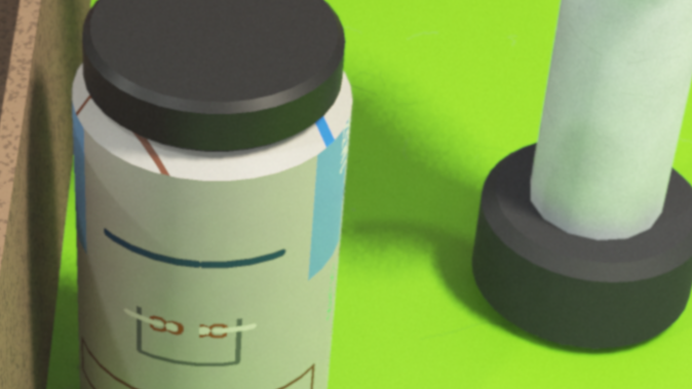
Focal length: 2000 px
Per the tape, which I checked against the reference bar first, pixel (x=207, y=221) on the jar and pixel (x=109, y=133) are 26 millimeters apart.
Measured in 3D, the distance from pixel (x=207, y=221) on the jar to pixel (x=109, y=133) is 26 millimeters.
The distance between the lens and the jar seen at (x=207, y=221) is 394 millimeters.
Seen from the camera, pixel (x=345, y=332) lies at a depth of 495 millimeters.
